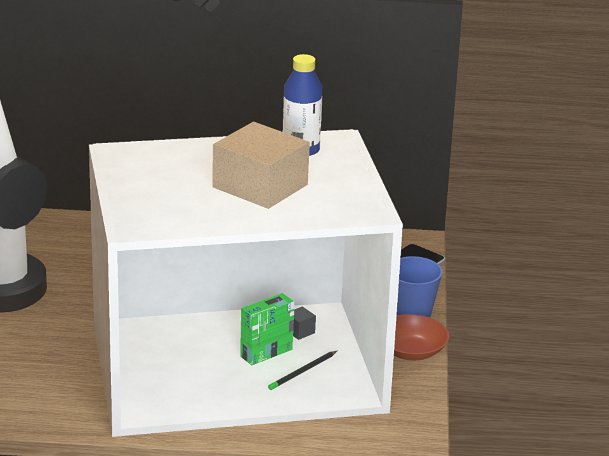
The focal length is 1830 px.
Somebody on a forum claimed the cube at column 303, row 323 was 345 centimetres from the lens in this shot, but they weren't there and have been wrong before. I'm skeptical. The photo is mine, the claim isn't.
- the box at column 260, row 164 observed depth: 241 centimetres
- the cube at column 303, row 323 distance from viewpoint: 268 centimetres
